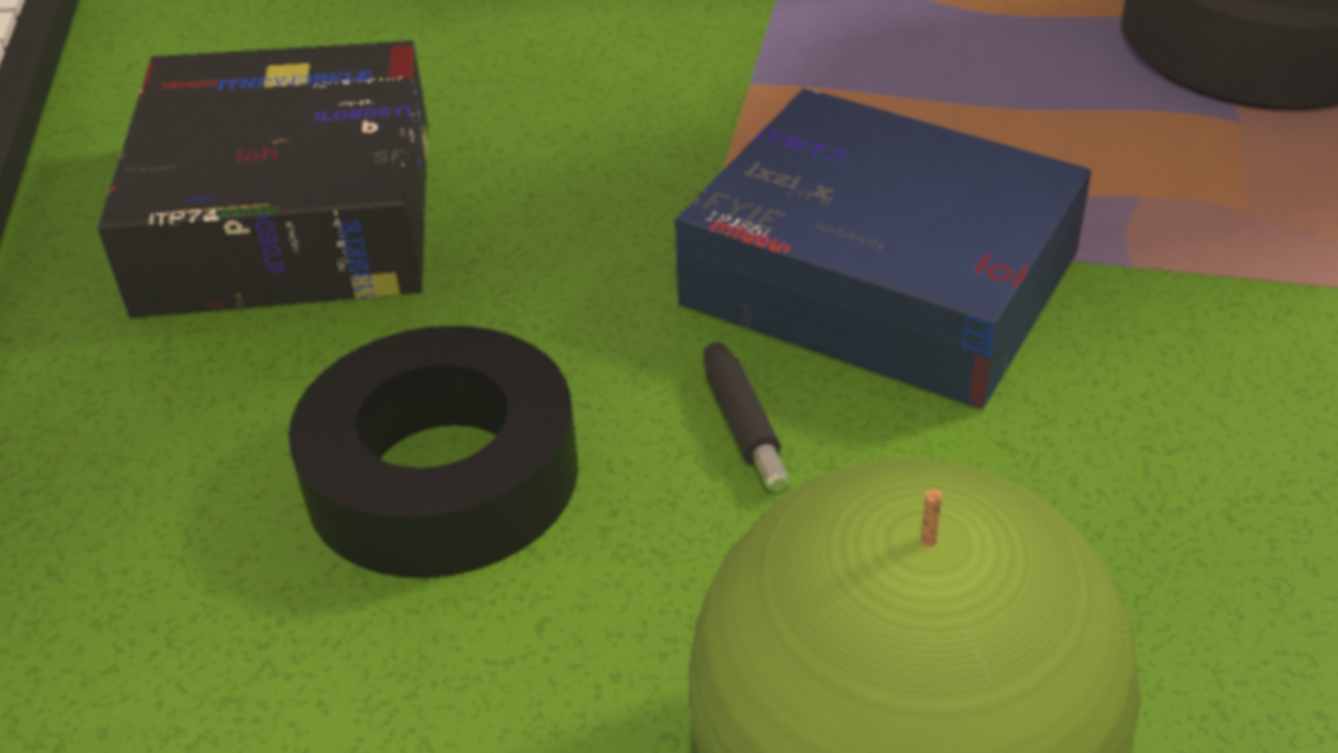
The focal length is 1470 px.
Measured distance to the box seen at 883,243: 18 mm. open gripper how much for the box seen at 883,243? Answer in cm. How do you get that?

18 mm can't be right, so I'll go by the picture.
Distance ≈ 37.0 cm
Edge pixels: (714, 178), (1050, 294)
Size in the image = √((1050 - 714)² + (294 - 178)²) = 355 px
Actual size = distance × size in the image / focal length = 37.0 × 355 / 1470 = 8.9 cm
